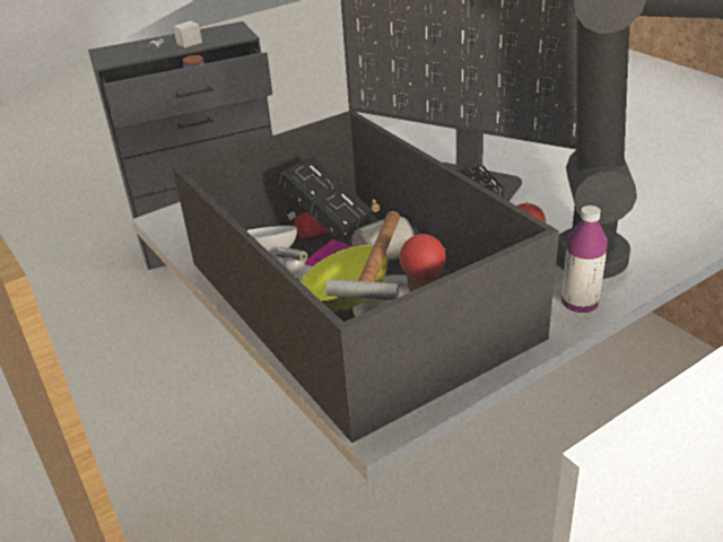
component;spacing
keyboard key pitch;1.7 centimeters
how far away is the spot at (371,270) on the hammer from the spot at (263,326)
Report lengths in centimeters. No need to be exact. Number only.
23
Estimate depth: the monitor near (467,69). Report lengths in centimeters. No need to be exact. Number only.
164
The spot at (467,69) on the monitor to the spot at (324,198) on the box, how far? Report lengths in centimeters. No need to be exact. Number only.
42
